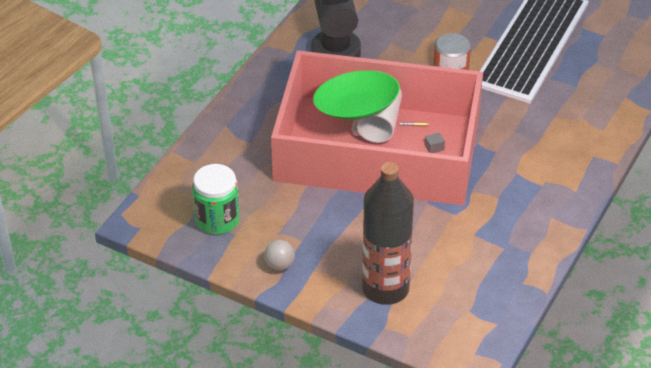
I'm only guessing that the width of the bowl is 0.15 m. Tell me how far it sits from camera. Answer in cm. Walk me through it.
Actual size ~ 16.6 cm
Edge pixels: (314, 95), (397, 95)
Size in pixels = 397 - 314 = 83 px
Focal length ~ 1590 px
Depth = focal length * actual size / size in pixels = 1590 * 16.6 / 83 = 318.0 cm
